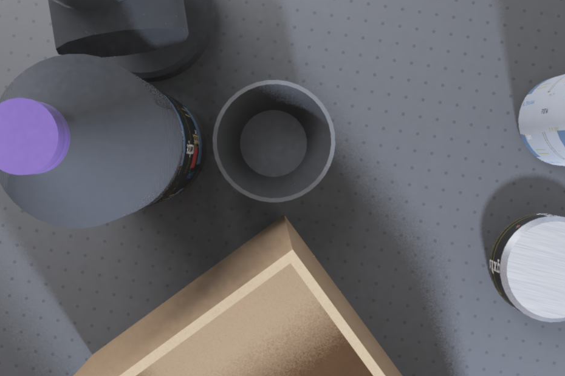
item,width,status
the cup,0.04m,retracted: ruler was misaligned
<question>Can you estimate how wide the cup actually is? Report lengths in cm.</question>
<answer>8.8 centimeters</answer>
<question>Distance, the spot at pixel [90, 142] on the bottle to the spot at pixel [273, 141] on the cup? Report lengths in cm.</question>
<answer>28.7 centimeters</answer>
